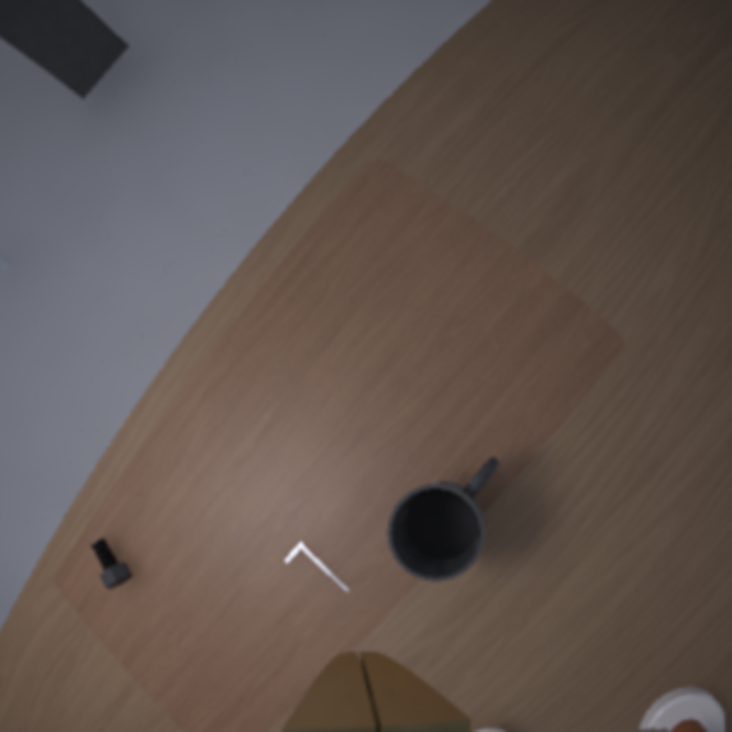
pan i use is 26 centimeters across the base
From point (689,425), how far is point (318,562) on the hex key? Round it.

37 centimeters

